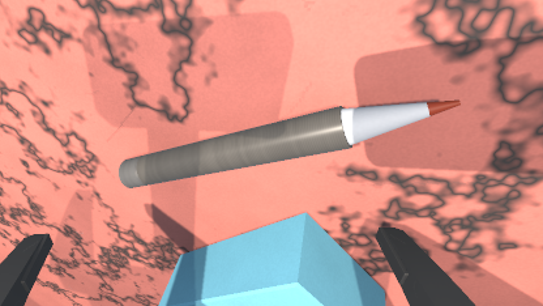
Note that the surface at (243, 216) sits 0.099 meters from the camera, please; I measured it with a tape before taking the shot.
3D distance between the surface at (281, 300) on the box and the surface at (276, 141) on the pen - 0.04 meters
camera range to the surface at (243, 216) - 0.099 meters
